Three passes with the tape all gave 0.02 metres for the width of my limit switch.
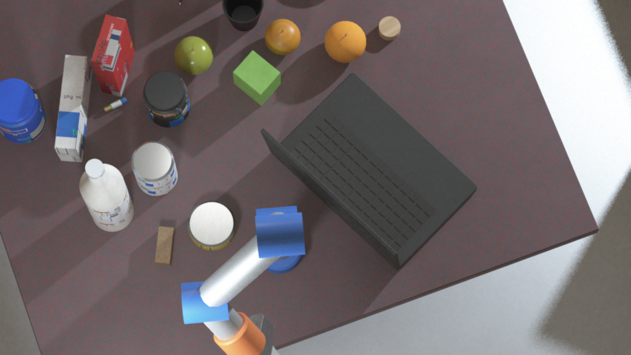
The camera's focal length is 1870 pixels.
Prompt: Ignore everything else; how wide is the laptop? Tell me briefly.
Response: Around 0.31 metres across.

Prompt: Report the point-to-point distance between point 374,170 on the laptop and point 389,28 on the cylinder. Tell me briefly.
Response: About 0.27 metres, straight-line.

